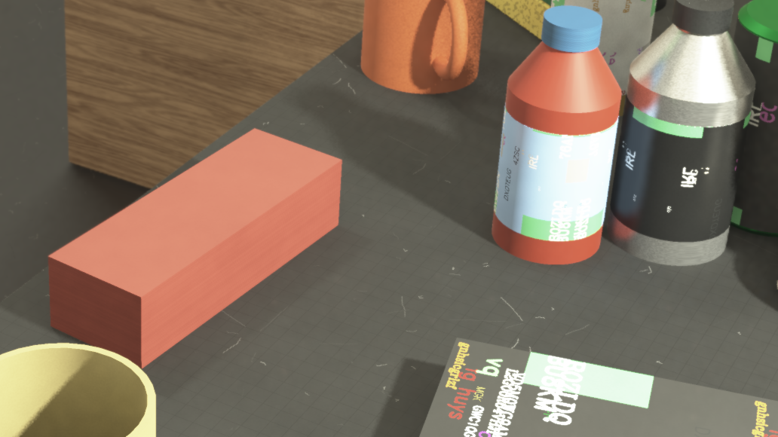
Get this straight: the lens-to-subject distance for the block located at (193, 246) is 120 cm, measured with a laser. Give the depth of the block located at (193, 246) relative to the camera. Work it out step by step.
Depth ≈ 120.0 cm, as given
So the depth is 120.0 cm.
